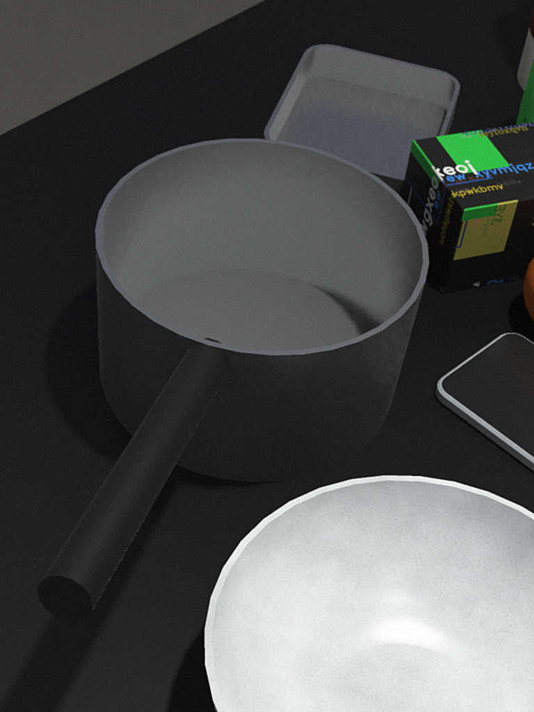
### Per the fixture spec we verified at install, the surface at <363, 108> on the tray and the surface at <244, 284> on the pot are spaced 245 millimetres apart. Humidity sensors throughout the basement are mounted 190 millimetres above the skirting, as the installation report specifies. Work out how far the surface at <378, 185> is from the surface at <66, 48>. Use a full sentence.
The 3D distance between the surface at <378, 185> and the surface at <66, 48> comes to 2192 millimetres.

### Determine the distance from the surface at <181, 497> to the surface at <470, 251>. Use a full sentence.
Between the surface at <181, 497> and the surface at <470, 251>, the distance is 276 millimetres.

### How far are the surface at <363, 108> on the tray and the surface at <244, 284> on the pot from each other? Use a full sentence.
The Euclidean distance from the surface at <363, 108> on the tray to the surface at <244, 284> on the pot measures 245 millimetres.

